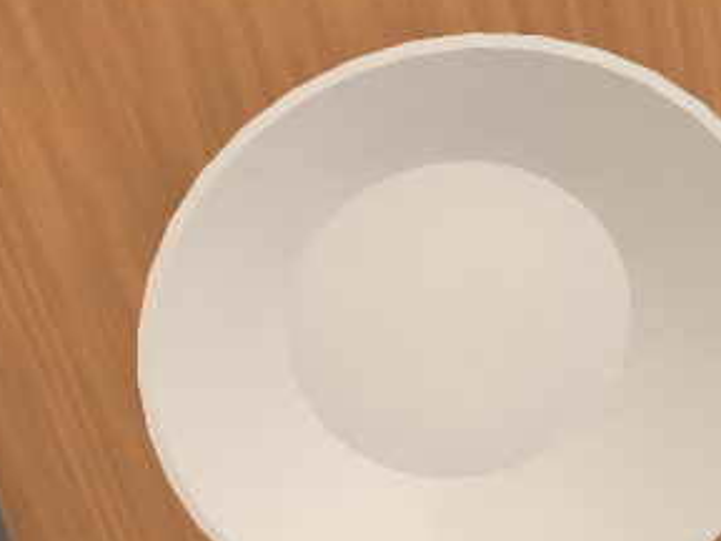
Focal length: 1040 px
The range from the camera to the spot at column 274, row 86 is 232 mm.
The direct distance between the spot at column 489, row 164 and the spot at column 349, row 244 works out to 37 mm.
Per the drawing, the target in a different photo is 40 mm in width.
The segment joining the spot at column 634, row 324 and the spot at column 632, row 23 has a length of 71 mm.
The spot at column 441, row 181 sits 240 mm from the camera.
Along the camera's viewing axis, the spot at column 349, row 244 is 244 mm out.
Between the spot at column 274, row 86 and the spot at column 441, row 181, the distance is 44 mm.
